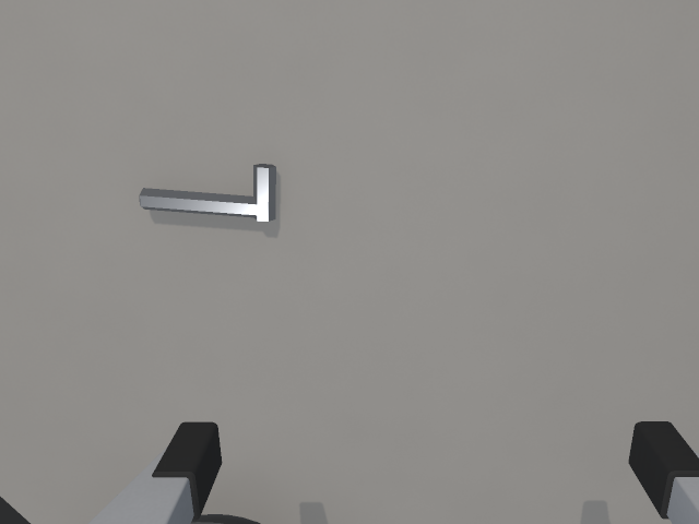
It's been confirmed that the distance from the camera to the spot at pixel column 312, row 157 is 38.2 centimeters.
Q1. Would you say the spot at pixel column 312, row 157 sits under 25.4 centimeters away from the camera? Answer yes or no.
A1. no

